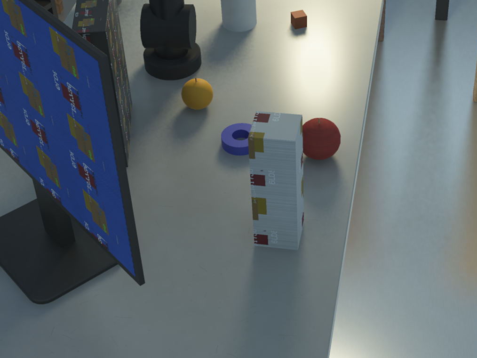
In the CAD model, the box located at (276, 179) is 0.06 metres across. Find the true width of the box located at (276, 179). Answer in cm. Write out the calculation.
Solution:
Real size ≈ 6.0 cm, as given
So the width is 6.0 cm.
